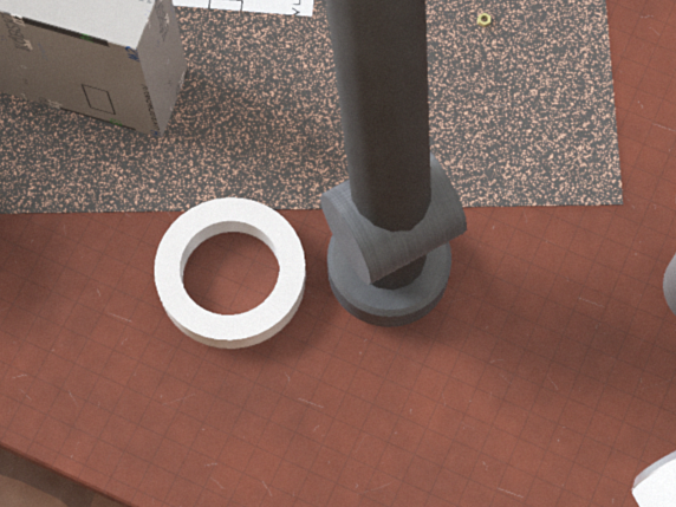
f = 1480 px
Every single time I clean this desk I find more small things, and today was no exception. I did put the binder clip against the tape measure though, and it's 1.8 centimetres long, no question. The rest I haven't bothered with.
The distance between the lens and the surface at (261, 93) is 118.8 centimetres.
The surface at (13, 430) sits 109.7 centimetres from the camera.
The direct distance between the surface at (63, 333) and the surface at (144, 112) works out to 18 centimetres.
